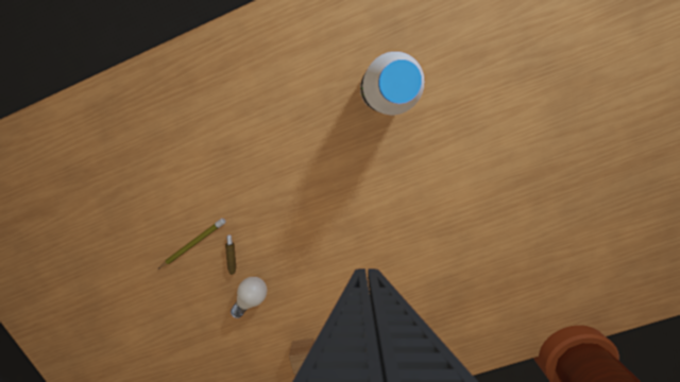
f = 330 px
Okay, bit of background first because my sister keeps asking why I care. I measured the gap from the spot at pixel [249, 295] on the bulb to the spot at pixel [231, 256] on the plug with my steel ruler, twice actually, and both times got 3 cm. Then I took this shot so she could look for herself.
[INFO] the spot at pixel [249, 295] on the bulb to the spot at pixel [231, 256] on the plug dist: 3 cm
